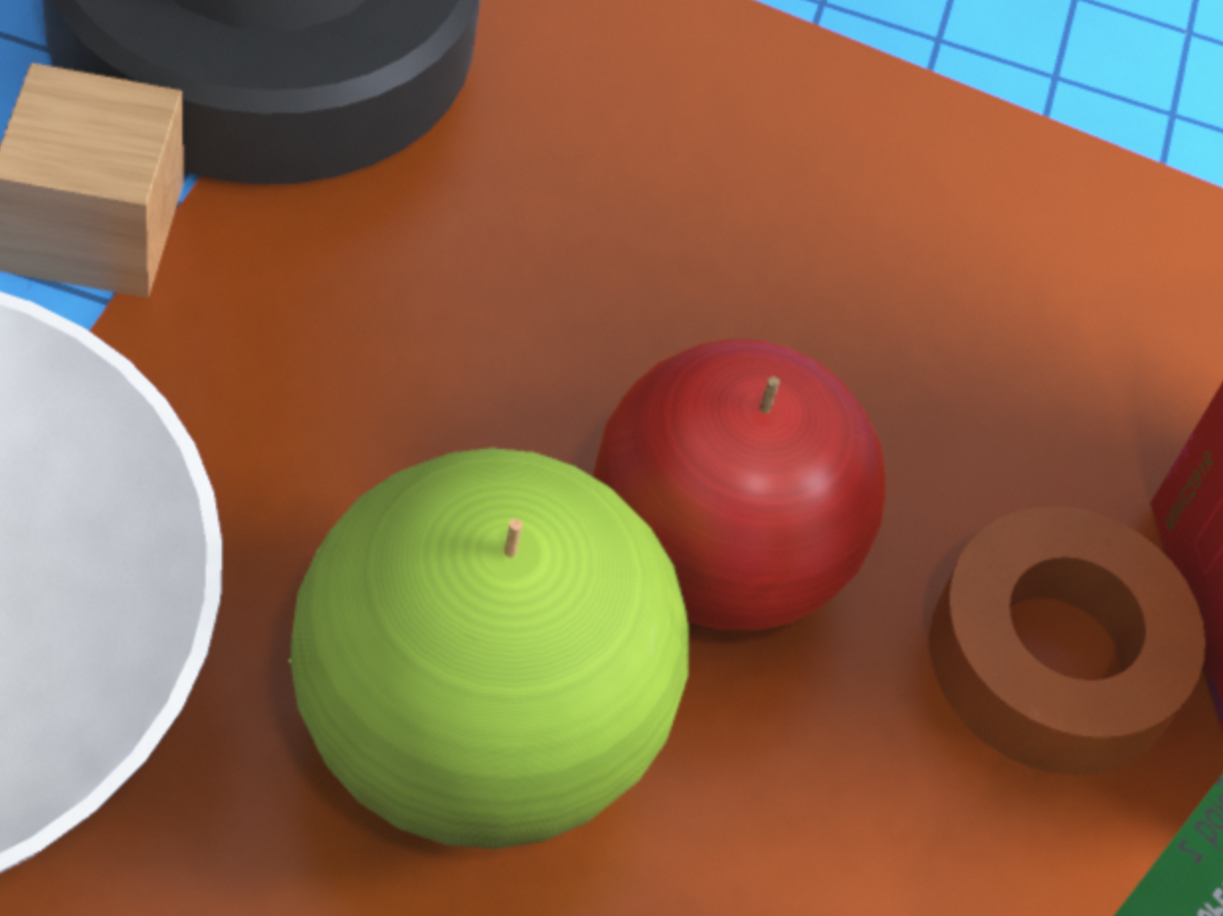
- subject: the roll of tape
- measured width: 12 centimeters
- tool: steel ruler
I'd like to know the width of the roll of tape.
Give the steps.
Real size ≈ 12.0 cm (from the question)
So the width is 12.0 cm.
